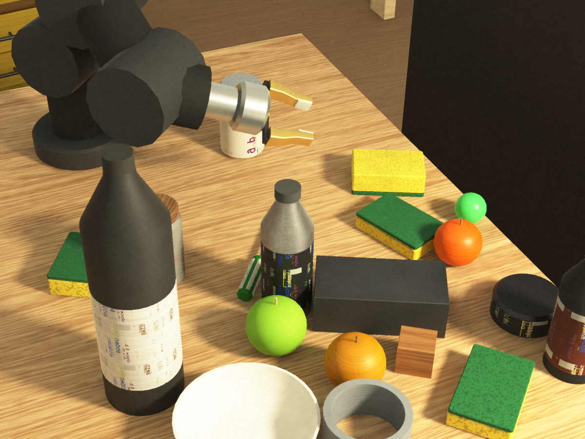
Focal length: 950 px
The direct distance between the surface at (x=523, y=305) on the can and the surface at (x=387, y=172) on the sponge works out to 12 inches.
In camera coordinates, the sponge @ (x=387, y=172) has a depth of 52.7 inches.
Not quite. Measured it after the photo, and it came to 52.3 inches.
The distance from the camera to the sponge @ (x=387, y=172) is 52.3 inches.
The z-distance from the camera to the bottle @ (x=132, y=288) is 35.9 inches.
